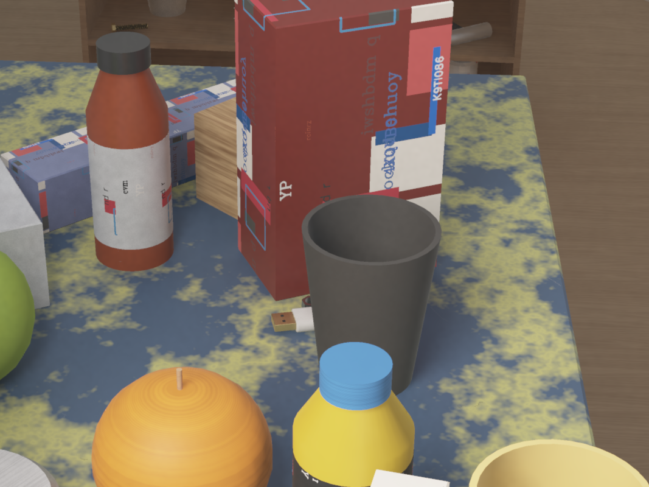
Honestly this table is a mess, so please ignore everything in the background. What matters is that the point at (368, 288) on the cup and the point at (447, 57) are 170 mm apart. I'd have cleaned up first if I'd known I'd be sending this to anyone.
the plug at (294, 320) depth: 881 mm
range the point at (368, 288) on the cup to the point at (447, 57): 170 mm
